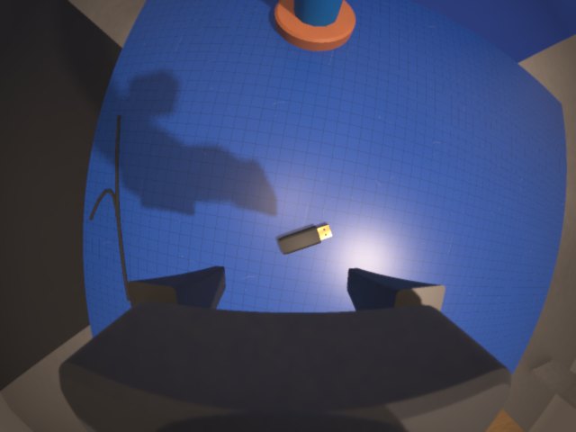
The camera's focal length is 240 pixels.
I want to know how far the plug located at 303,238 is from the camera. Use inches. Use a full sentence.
Relative to the camera, the plug located at 303,238 sits at a depth of 9 inches.
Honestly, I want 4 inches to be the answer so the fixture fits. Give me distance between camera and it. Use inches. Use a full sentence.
The distance between the lens and the plug located at 303,238 is 9 inches.
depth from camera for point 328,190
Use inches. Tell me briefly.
The depth at point 328,190 is 9 inches.
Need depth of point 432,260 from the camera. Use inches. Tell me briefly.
Point 432,260 is at a depth of 10 inches.
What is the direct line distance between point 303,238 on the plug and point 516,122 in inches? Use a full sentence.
A straight line from point 303,238 on the plug to point 516,122 would be 14 inches long.
